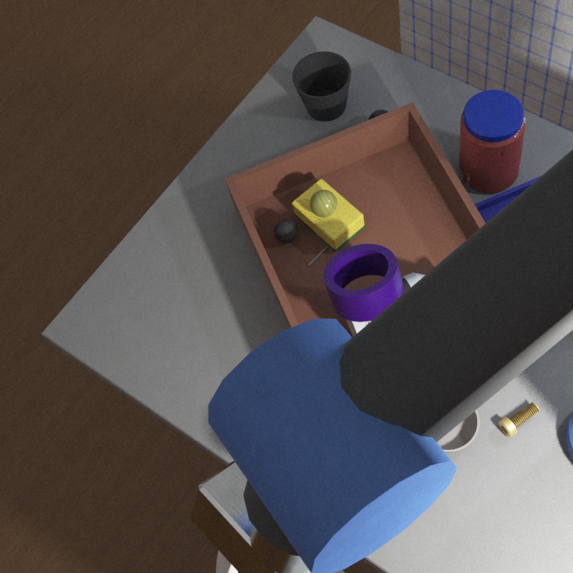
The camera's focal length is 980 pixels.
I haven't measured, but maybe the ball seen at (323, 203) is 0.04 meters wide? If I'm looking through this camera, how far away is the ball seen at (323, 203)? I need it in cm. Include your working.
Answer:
Physical size ≈ 3.9 cm
Edge pixels: (309, 203), (337, 203)
Apparent size = 337 - 309 = 28 px
Distance from the camera = focal length · physical size / apparent size = 980 · 3.9 / 28 = 136.5 cm
